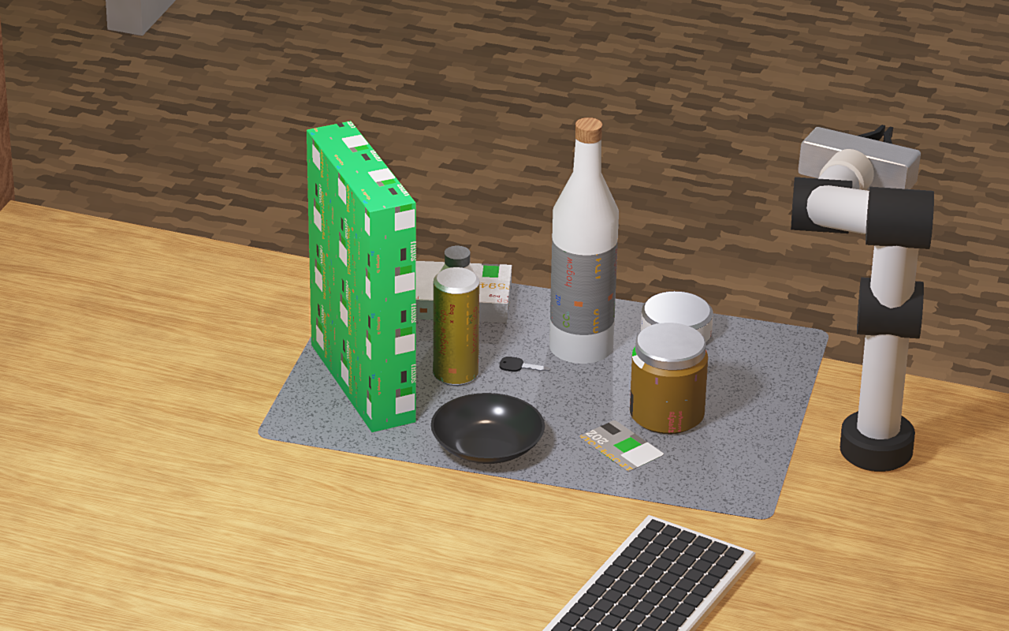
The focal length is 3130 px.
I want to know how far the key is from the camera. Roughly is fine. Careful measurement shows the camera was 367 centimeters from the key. 367 centimeters.
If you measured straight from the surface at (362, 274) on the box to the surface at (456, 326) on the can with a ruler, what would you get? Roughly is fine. It comes to 17 centimeters.
